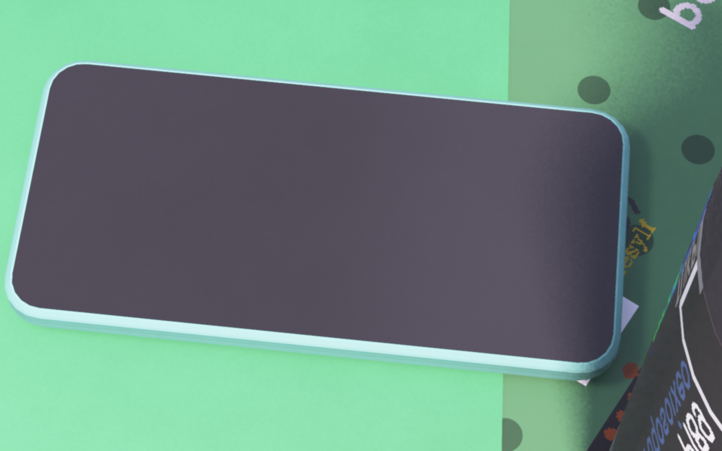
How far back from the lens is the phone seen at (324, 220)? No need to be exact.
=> approx. 18 inches
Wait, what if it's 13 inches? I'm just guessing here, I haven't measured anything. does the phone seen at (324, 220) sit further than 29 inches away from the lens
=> no
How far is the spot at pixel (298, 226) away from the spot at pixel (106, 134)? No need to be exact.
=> approx. 2 inches
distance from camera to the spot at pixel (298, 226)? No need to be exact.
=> approx. 18 inches
